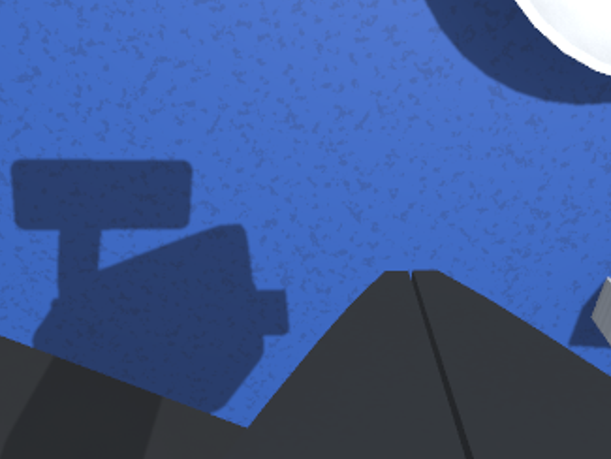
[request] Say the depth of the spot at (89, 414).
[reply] 0.317 m
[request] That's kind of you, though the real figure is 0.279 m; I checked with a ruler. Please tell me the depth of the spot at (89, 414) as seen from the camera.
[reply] 0.279 m
